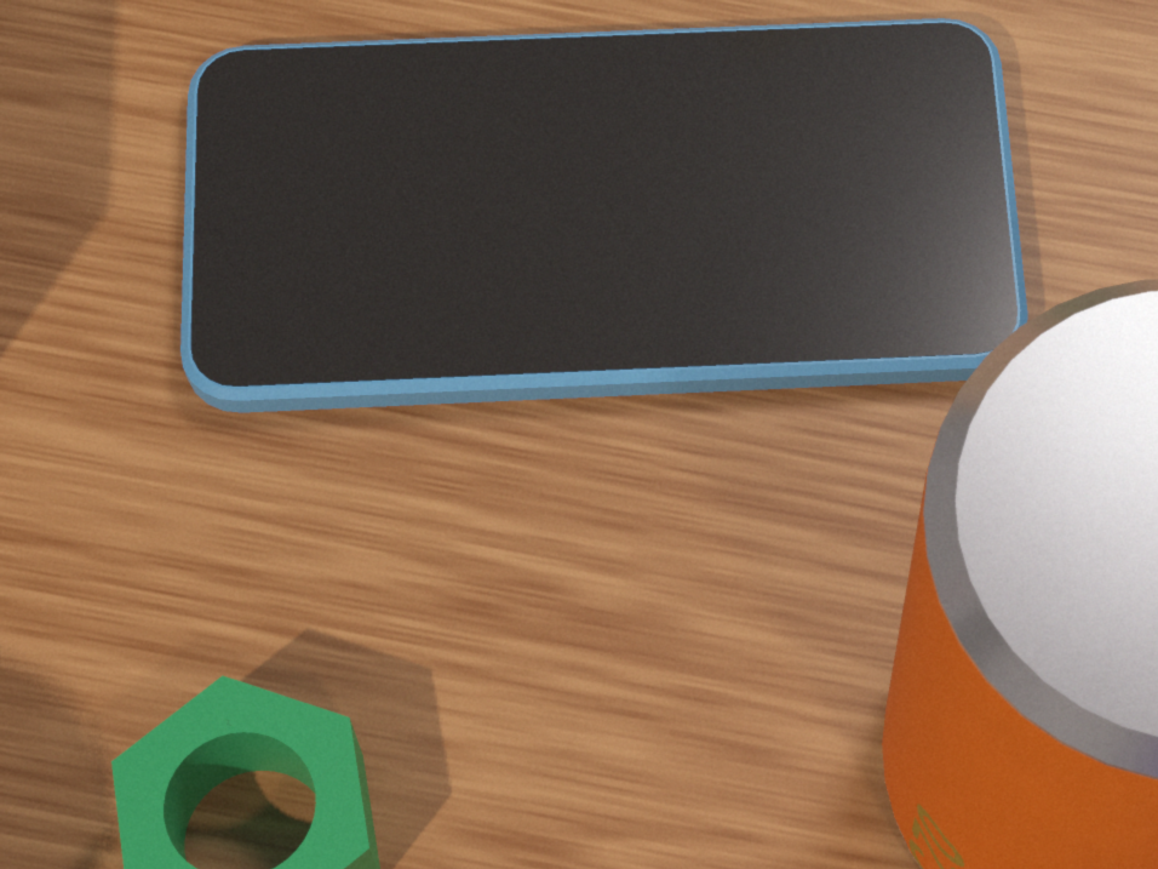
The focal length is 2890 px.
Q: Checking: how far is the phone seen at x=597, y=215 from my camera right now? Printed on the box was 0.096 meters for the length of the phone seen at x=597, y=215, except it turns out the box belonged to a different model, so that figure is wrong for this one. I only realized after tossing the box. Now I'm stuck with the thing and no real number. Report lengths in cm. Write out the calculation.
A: True size ≈ 14.9 cm
Endpoints: (184, 231), (1014, 194)
Apparent size = √((1014 - 184)² + (231 - 194)²) = 831 px
Distance = focal length · true size / apparent size = 2890 · 14.9 / 831 = 51.8 cm
